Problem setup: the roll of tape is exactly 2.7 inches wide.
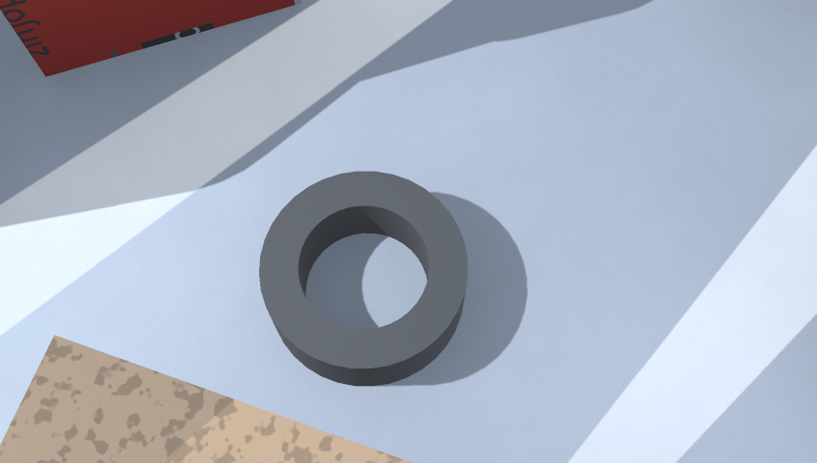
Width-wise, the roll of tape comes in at 2.7 inches.
